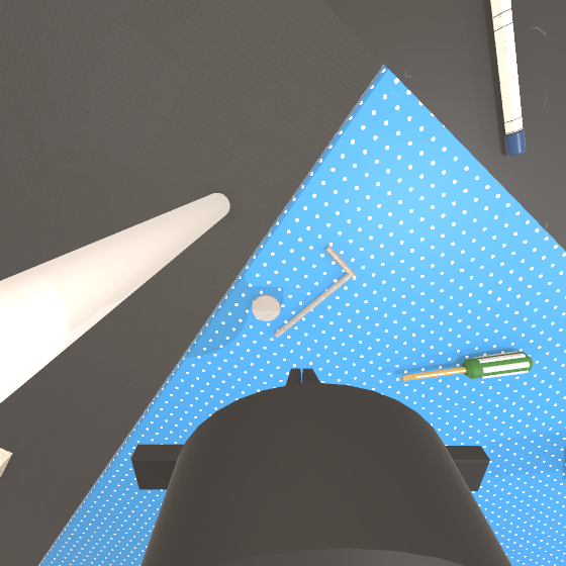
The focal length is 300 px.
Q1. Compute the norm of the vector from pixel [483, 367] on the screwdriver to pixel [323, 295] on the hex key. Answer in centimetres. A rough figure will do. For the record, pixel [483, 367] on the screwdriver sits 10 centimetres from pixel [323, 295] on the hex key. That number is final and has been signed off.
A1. 10

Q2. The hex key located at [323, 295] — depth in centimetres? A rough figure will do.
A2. 16

